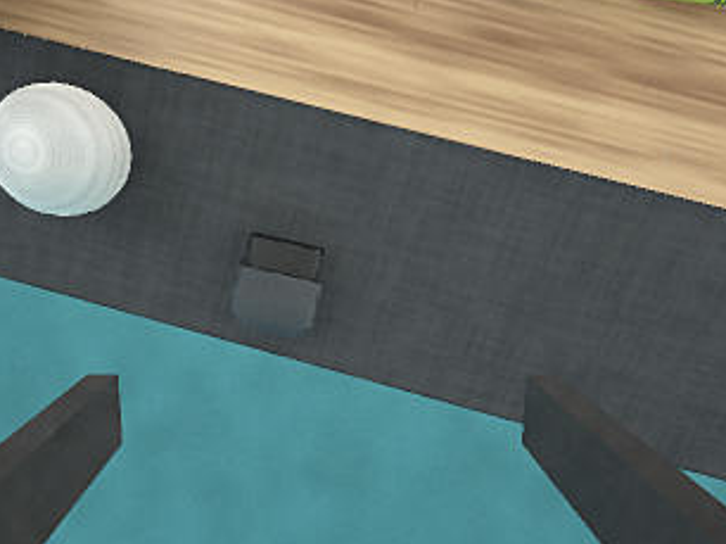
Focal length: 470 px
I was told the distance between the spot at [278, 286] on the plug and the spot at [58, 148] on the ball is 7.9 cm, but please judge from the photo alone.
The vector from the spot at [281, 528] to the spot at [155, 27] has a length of 41 cm.
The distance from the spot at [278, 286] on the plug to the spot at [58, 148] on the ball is 7.7 cm.
